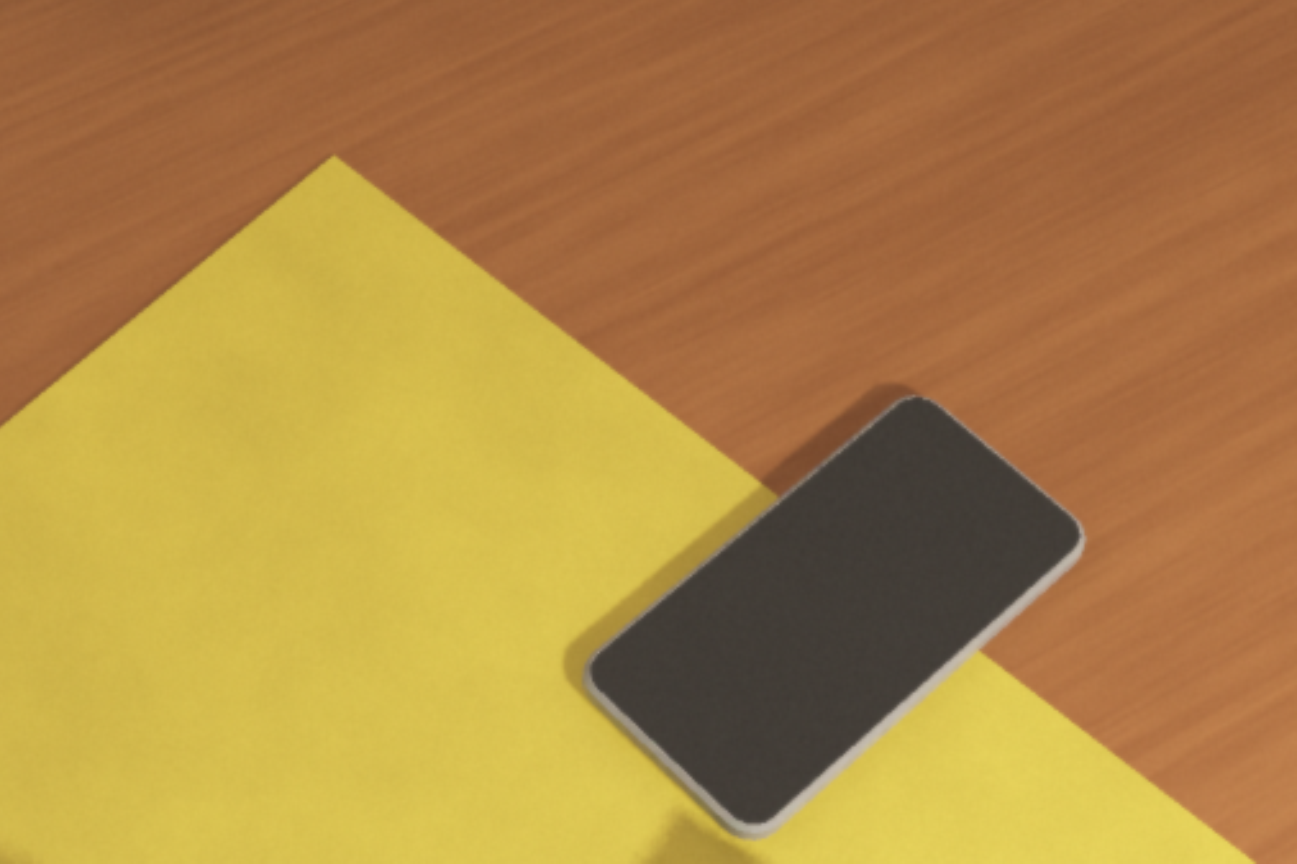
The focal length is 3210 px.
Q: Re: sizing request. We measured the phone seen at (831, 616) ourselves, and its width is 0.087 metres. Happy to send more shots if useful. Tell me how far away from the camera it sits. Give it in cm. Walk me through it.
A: Actual size ≈ 8.7 cm (from the question)
Edge pixels: (754, 521), (916, 703)
Apparent size = √((916 - 754)² + (703 - 521)²) = 244 px
Distance from the camera = focal length × actual size / apparent size = 3210 × 8.7 / 244 = 114.5 cm
